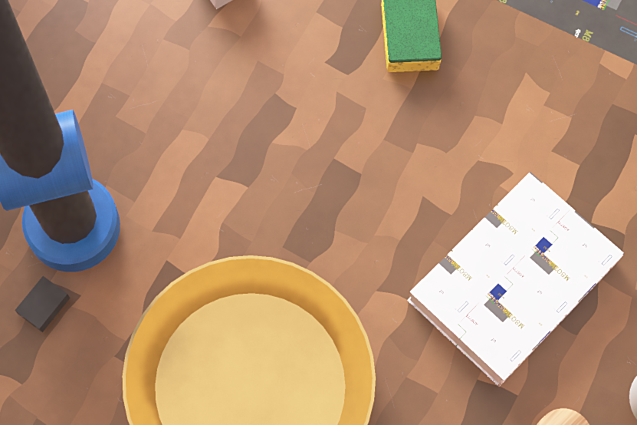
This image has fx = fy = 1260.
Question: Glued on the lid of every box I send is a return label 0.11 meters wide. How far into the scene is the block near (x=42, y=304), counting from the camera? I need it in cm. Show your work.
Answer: Actual size ≈ 4.4 cm
Endpoints: (28, 321), (56, 286)
Apparent size = √((56 - 28)² + (321 - 286)²) = 45 px
Distance from the camera = focal length · actual size / apparent size = 1260 · 4.4 / 45 = 123.2 cm
